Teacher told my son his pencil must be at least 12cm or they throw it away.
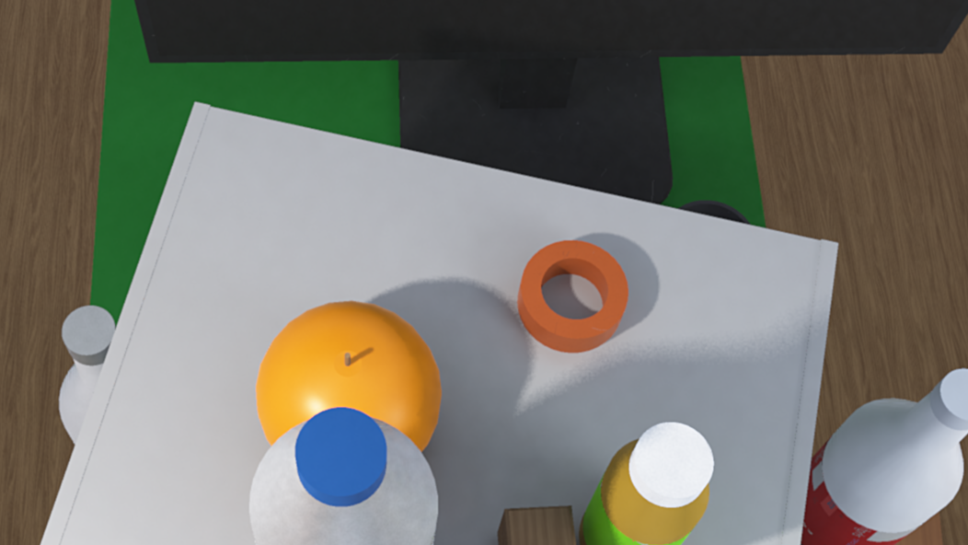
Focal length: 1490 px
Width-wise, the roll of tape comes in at 5cm.
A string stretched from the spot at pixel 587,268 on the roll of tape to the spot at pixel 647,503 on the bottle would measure 16.8cm.
